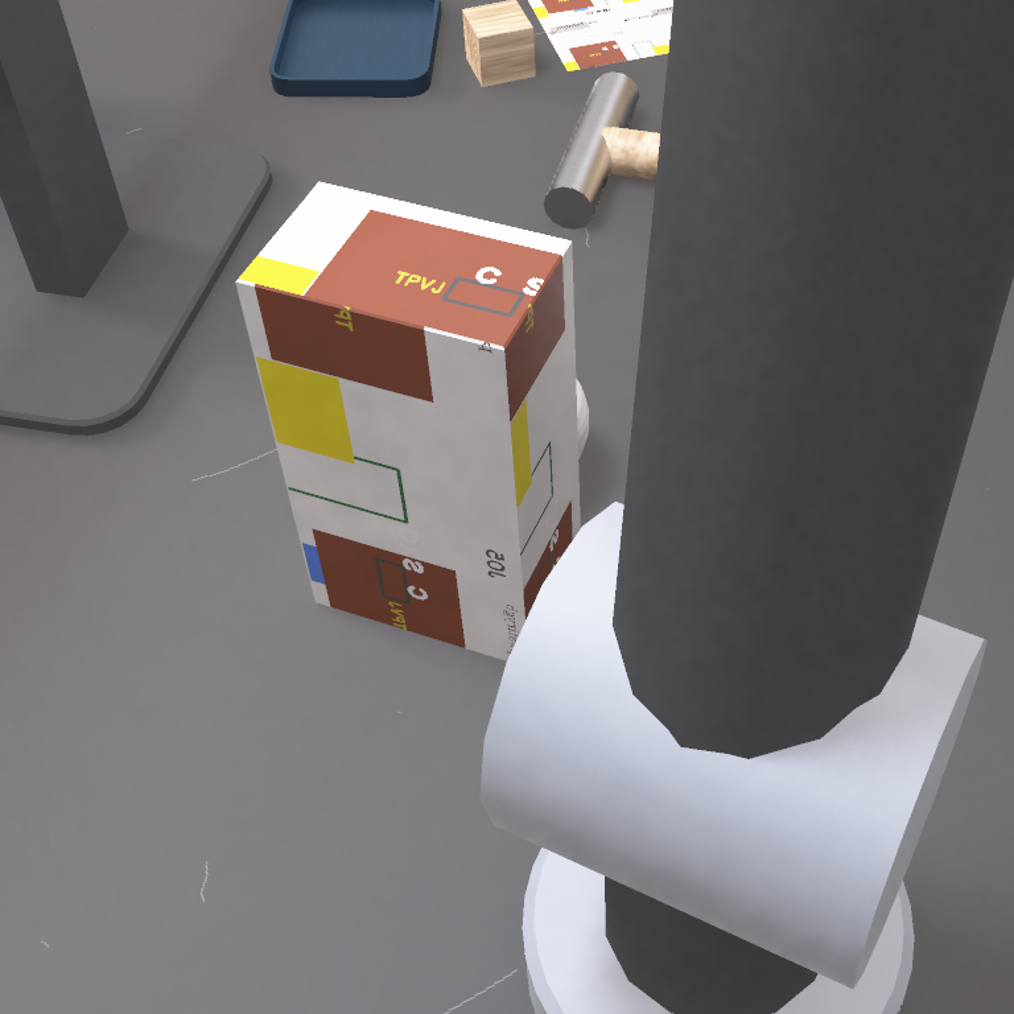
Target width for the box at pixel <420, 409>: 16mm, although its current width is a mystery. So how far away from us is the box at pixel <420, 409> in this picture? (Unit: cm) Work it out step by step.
Real size ≈ 11.1 cm
Edges: (271, 425), (576, 417)
Size in pixels = √((576 − 271)² + (425 − 417)²) = 305 px
Focal length ≈ 1480 px
Depth = focal length × real size / size in pixels = 1480 × 11.1 / 305 = 53.9 cm
